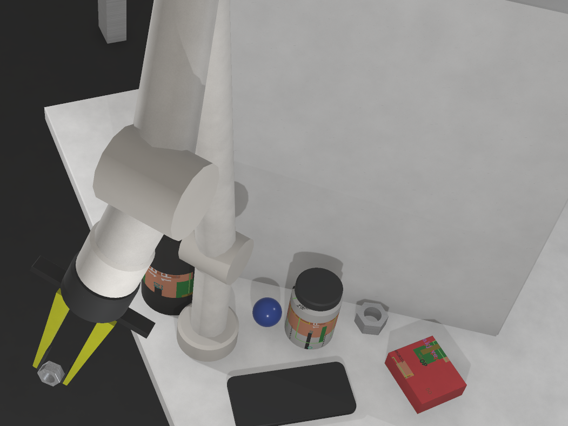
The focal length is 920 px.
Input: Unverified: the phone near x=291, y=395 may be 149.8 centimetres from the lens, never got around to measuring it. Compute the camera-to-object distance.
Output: The phone near x=291, y=395 has a depth from the camera of 117.4 centimetres.
